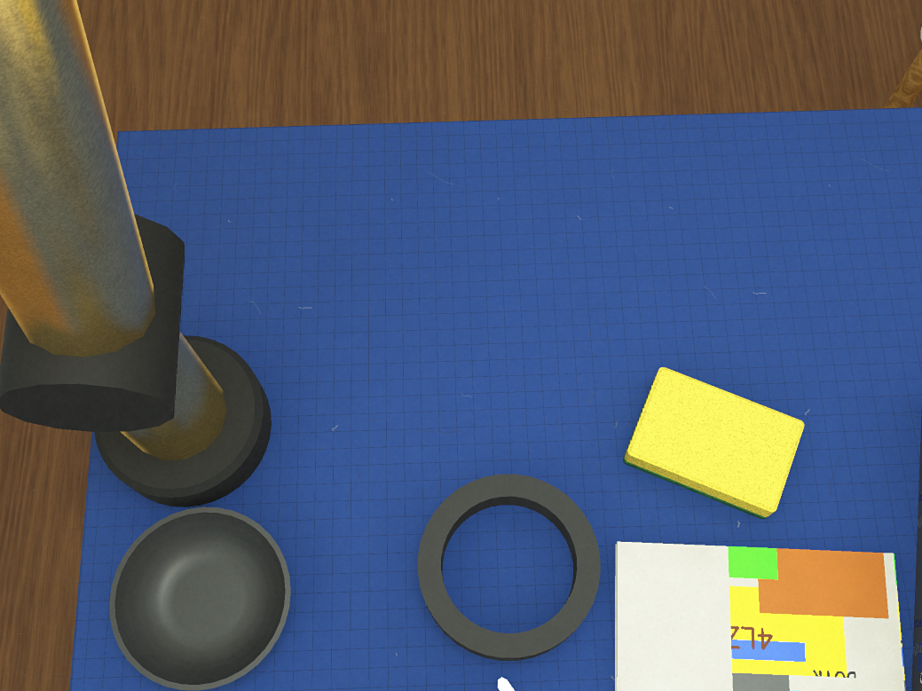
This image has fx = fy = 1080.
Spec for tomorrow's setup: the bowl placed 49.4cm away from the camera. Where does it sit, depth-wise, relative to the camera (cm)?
61.7
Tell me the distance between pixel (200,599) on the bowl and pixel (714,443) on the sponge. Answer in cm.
30.8
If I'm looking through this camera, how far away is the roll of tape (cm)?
61.6
